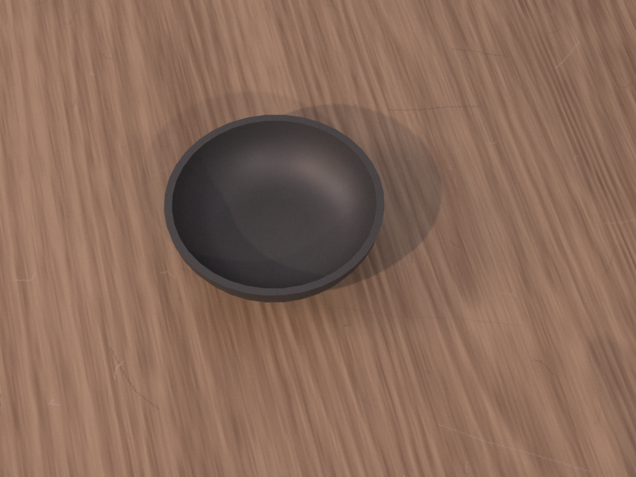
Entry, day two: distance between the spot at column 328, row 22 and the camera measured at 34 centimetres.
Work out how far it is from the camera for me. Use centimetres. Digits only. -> 34
